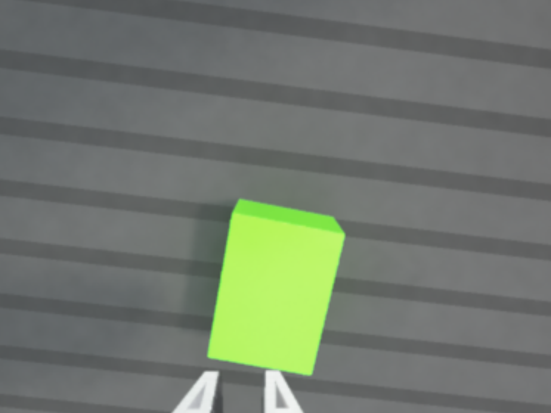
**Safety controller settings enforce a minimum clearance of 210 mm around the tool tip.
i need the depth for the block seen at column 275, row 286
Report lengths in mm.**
Approx. 238 mm

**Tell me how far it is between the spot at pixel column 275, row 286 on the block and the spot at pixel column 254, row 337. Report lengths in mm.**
Approx. 31 mm

